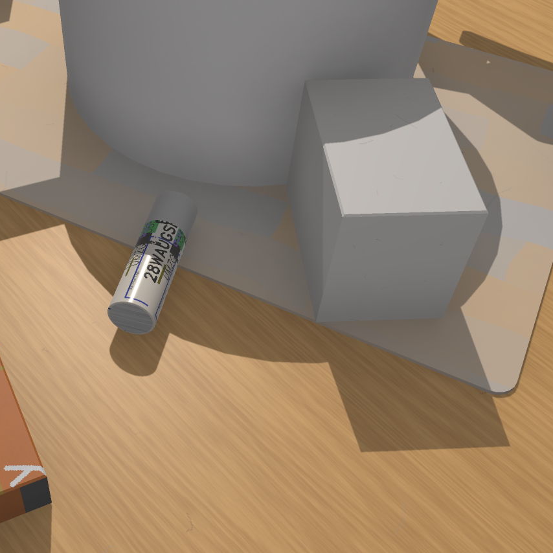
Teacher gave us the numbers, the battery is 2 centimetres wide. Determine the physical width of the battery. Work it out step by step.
Actual span ≈ 2.0 cm, as given
No estimate is needed, so the answer is 2.0 cm.
